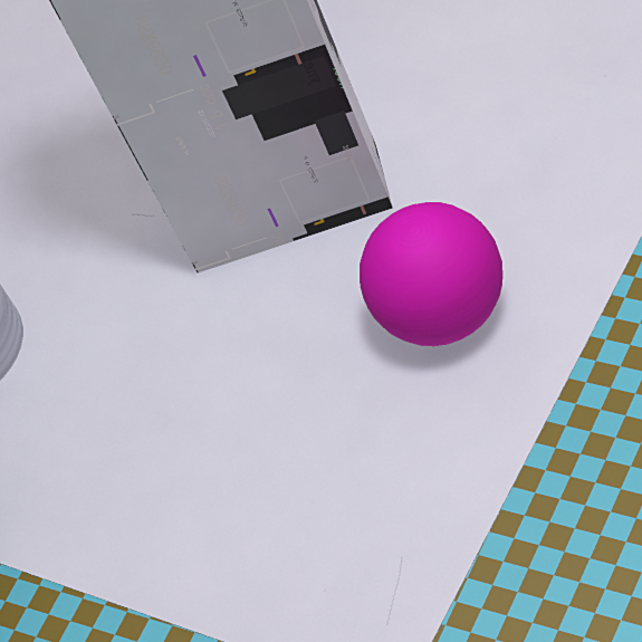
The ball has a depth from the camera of 34.2 inches.
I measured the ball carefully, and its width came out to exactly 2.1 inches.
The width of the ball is 2.1 inches.
